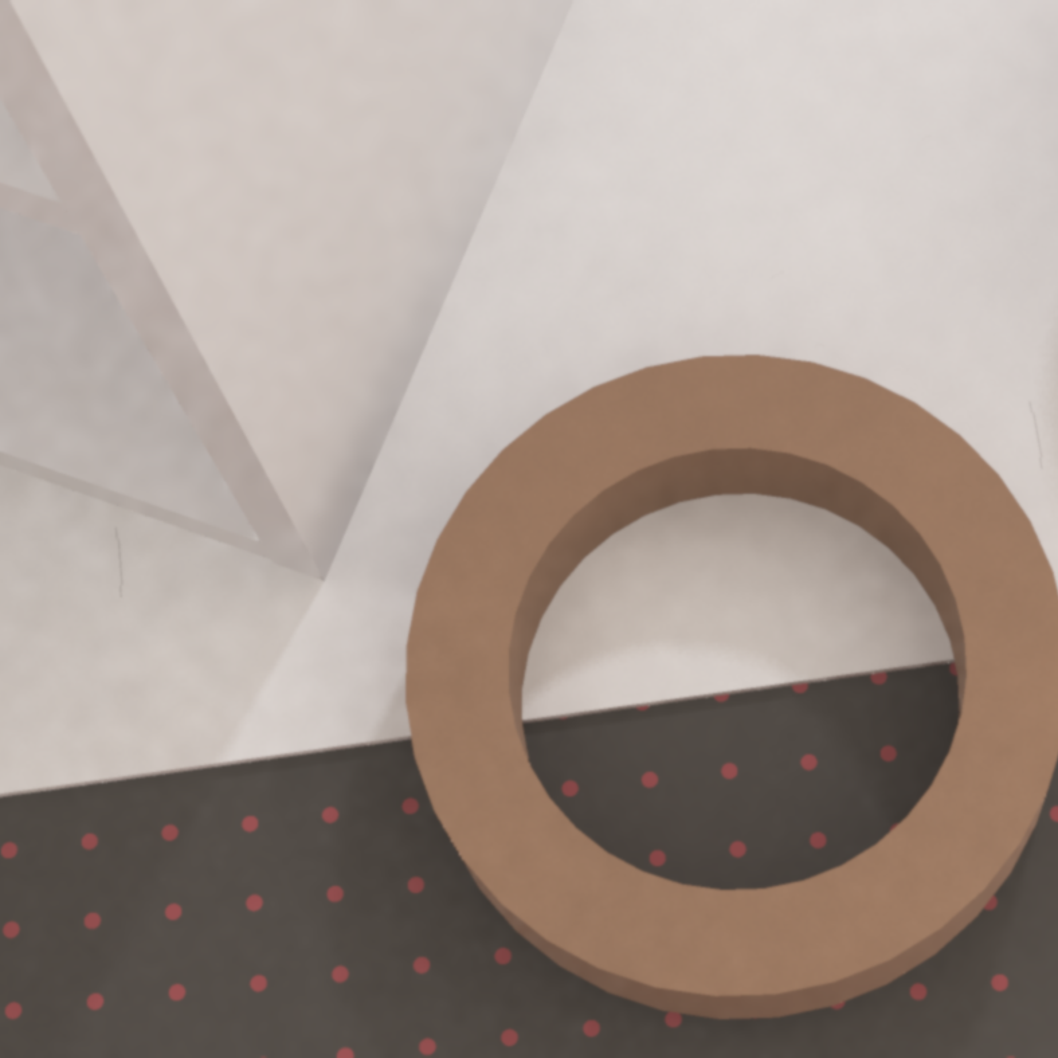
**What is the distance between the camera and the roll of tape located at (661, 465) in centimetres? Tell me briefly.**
Looks like 49 cm.

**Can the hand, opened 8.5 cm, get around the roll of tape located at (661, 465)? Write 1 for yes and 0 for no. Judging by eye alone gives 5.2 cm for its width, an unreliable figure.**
0.

